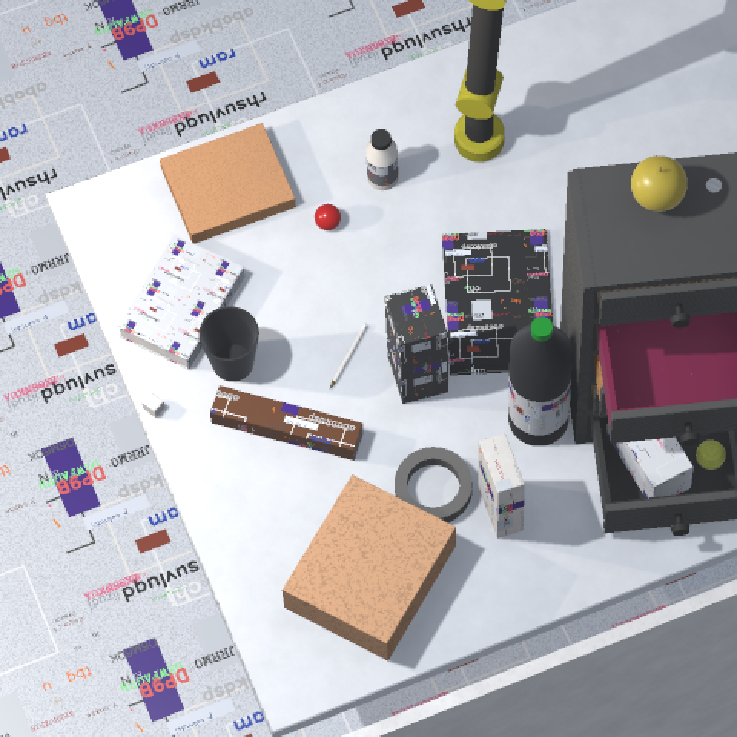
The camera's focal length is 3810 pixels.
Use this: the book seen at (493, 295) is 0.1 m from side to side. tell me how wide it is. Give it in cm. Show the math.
True span = 10.0 cm (from the question)
No estimate is needed, so the answer is 10.0 cm.
